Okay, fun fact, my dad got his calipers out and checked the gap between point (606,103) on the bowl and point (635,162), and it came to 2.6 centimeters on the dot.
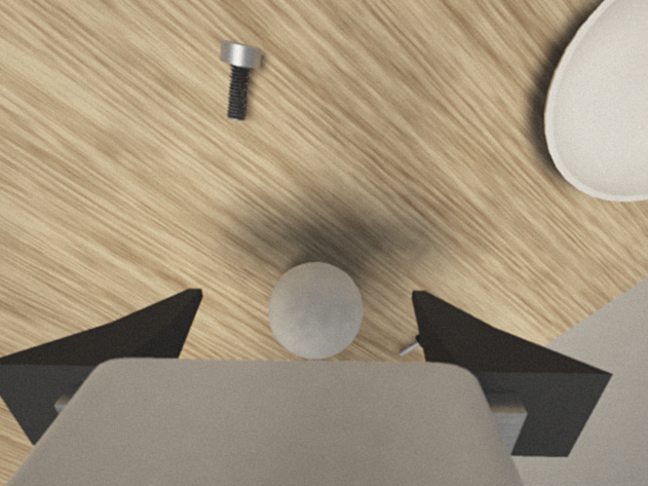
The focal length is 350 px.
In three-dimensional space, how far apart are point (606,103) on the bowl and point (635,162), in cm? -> 2.6 centimeters.
